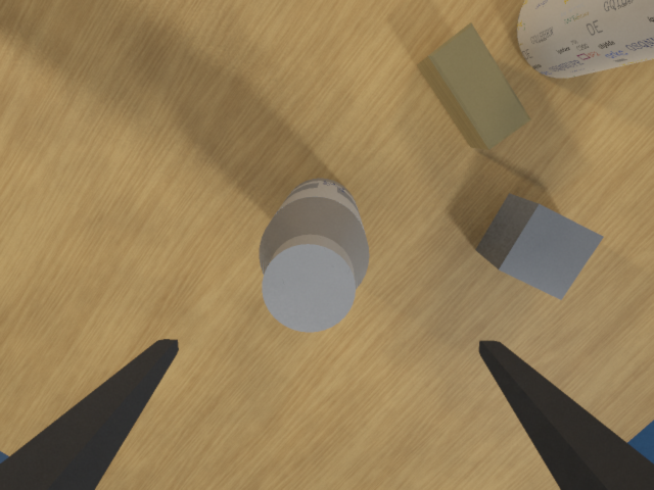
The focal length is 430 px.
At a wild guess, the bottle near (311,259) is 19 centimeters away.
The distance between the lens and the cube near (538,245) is 22.1 centimeters.
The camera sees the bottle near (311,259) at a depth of 13.6 centimeters.
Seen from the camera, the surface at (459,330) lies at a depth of 27.6 centimeters.
